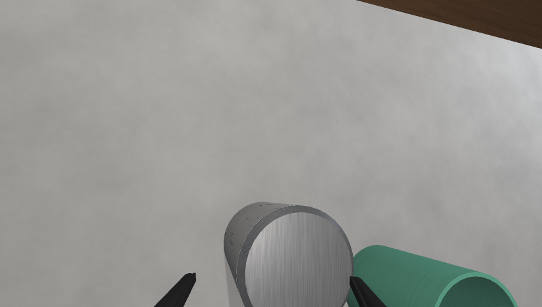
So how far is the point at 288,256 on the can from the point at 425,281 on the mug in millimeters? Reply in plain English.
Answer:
approx 115 millimetres
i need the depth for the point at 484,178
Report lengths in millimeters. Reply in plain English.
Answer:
I'd say 341 millimetres.
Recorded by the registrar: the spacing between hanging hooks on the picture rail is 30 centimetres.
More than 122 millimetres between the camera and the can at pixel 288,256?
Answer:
yep
